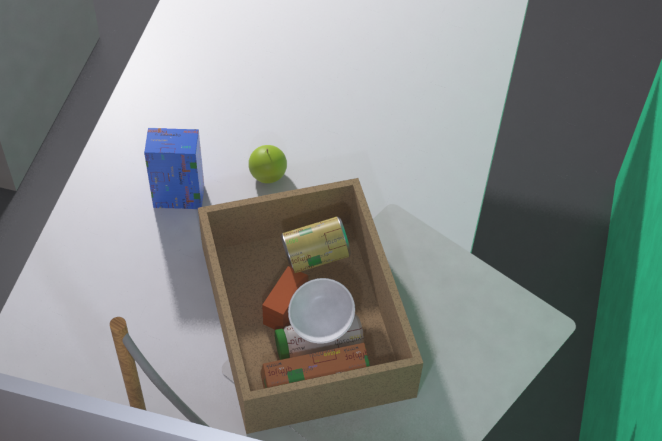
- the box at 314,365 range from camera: 1.84m
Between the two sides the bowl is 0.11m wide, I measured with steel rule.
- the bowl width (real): 0.11m
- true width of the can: 0.07m
